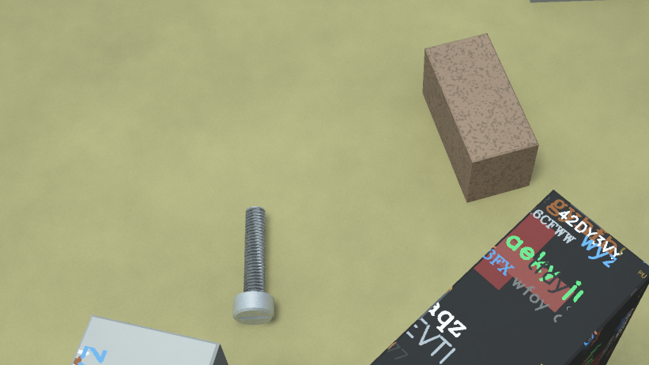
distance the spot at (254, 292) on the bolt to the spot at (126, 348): 0.175 meters.
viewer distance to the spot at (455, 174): 0.506 meters.
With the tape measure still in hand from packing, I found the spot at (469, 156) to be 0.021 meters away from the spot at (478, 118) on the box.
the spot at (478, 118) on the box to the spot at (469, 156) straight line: 0.021 meters.
